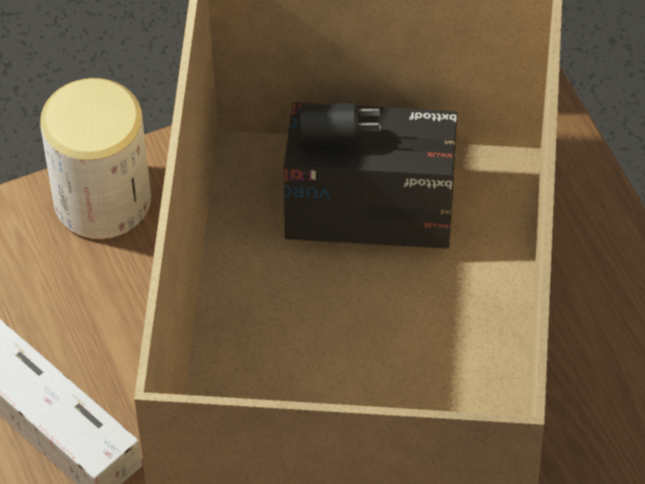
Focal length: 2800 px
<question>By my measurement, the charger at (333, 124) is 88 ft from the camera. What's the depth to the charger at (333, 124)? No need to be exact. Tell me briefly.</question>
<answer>Roughly 7 ft. The 88 ft figure must have the wrong number or unit.</answer>
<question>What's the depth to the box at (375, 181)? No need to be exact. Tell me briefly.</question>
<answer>The depth is 7 ft.</answer>
